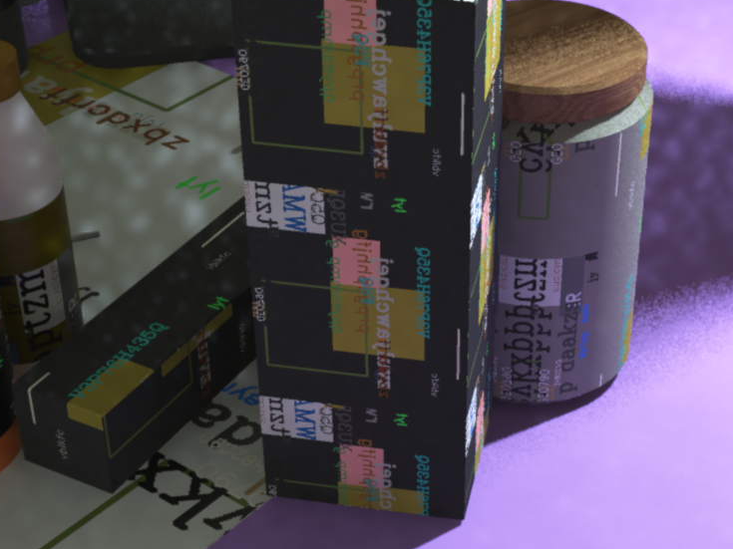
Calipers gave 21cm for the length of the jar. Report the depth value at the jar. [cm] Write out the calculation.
Physical span ≈ 21.0 cm (given)
Edges: (567, 399), (580, 3)
Apparent span = √((580 - 567)² + (399 - 3)²) = 396 px
Focal length ≈ 1680 px
Distance from the camera = focal length × physical span / apparent span = 1680 × 21.0 / 396 = 89.1 cm
